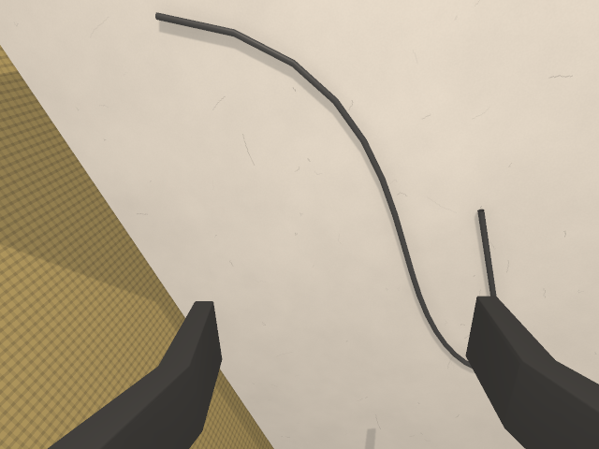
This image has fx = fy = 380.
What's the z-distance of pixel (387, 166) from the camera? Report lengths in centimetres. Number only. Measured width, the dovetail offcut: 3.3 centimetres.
20.5
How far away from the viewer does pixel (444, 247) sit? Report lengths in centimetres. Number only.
22.1
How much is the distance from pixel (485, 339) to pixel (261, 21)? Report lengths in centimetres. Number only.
16.7
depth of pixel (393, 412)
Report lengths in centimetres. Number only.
30.5
